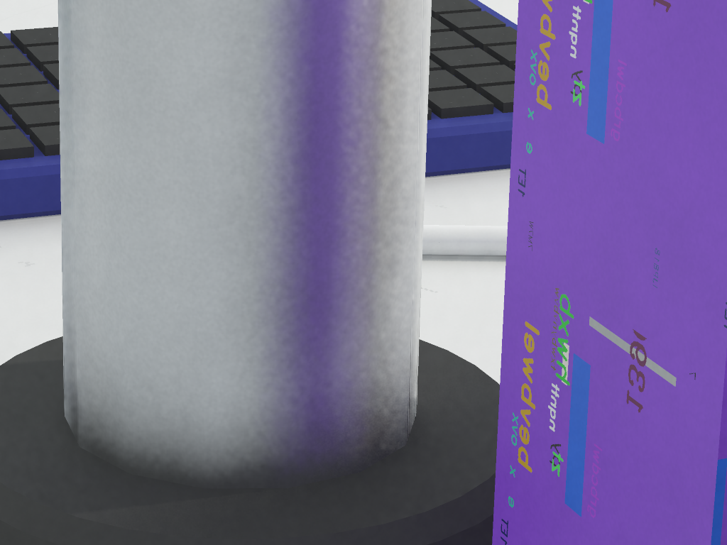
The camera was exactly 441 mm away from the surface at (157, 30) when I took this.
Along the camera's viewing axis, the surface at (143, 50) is 443 mm out.
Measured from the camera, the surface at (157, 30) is 441 mm away.
